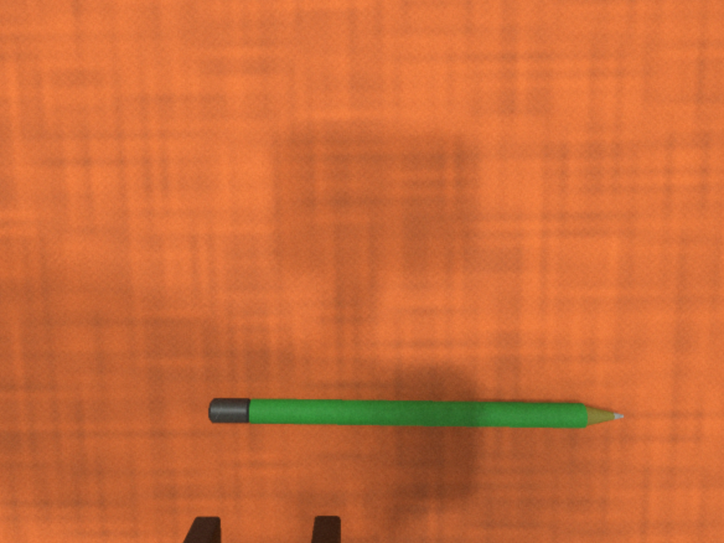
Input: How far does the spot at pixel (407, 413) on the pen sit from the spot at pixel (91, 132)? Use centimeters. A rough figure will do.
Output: 14 cm
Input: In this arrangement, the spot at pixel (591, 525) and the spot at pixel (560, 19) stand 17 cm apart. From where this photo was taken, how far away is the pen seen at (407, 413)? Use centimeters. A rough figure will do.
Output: 19 cm
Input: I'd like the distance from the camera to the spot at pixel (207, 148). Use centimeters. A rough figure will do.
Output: 18 cm
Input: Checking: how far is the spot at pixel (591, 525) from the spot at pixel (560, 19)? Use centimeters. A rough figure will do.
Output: 17 cm
